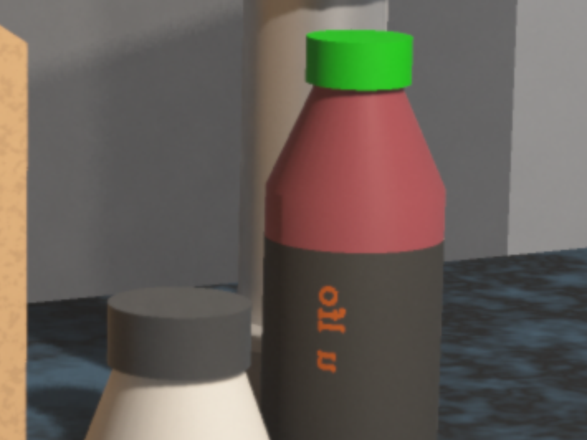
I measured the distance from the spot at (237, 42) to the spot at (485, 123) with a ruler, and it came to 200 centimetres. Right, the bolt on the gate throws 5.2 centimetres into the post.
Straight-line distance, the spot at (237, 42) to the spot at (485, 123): 200 centimetres.
